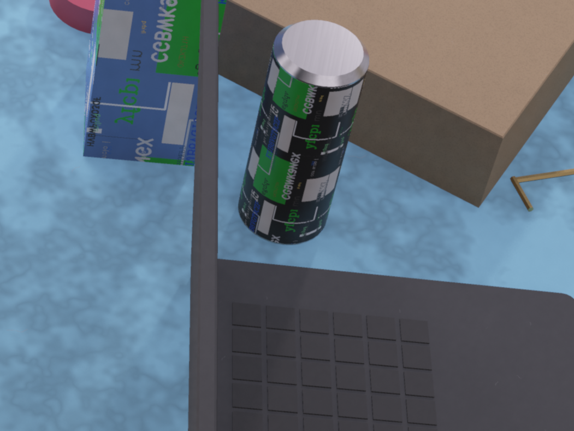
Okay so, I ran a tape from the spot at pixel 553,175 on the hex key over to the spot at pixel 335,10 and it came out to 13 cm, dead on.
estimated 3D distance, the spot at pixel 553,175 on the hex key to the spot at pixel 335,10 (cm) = 13
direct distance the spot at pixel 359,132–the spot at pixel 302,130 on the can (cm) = 10
